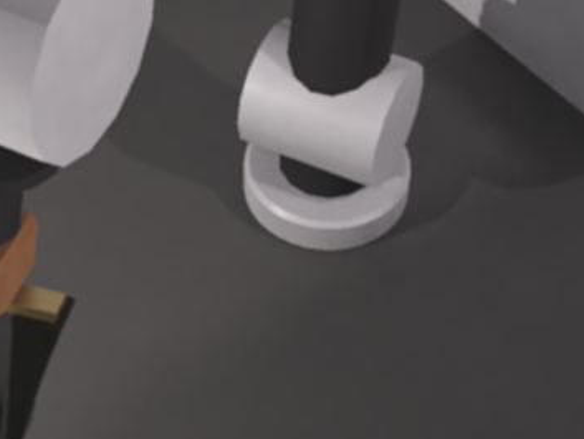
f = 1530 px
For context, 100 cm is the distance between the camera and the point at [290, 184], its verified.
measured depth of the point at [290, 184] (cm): 100
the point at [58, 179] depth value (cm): 103.4
